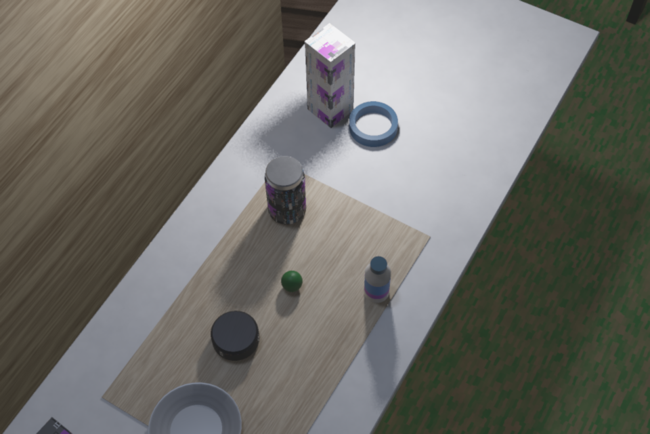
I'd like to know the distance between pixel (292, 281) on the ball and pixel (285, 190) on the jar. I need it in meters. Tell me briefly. Roughly 0.17 meters in a straight line.
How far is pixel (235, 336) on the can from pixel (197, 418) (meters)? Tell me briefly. That's roughly 0.15 meters.
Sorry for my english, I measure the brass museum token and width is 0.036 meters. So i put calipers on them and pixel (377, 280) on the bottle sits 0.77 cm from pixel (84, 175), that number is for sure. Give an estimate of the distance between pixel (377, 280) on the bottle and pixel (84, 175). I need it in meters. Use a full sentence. Roughly 0.77 meters. The 0.77 cm figure must have the wrong number or unit.
